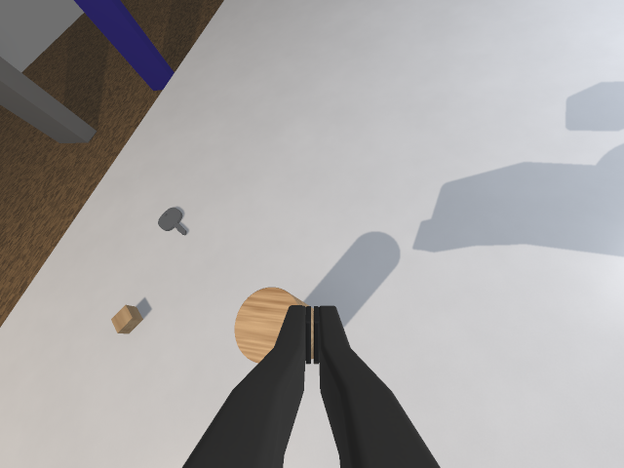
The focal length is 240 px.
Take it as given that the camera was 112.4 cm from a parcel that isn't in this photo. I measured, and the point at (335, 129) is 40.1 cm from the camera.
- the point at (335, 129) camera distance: 40.1 cm.
